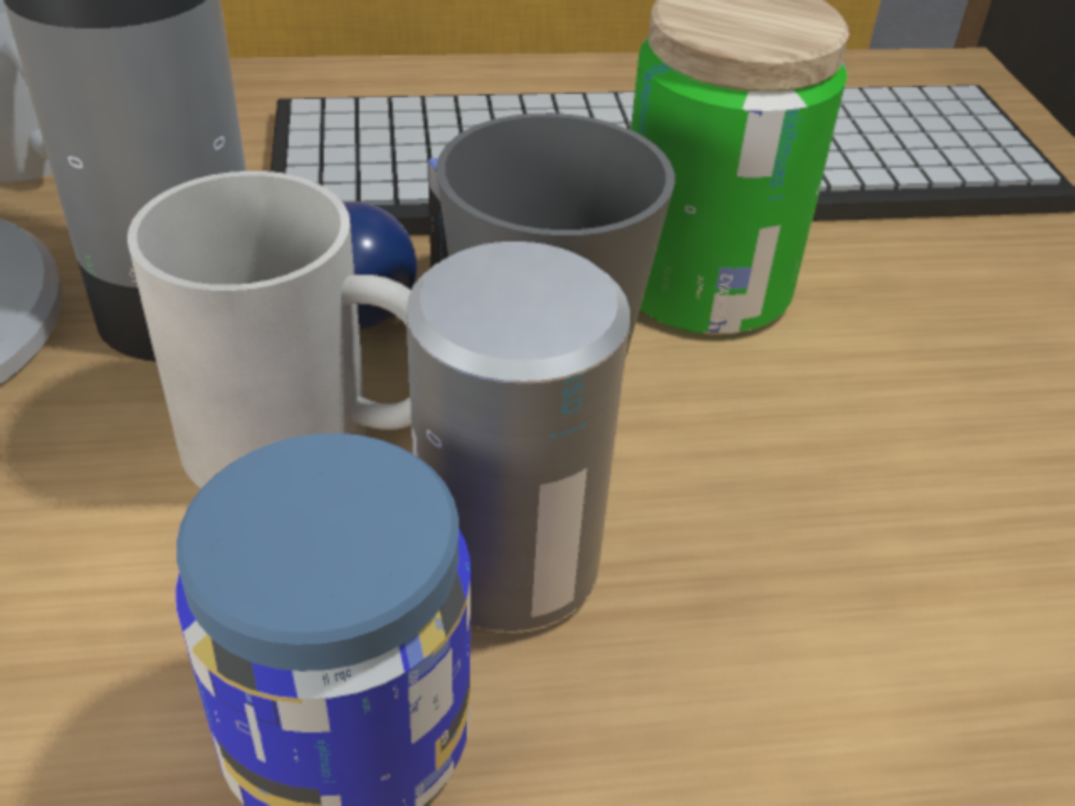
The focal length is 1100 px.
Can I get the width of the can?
6.3 centimetres.
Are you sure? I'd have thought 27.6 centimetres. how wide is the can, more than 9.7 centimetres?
No.
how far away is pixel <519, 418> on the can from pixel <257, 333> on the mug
10.8 centimetres.
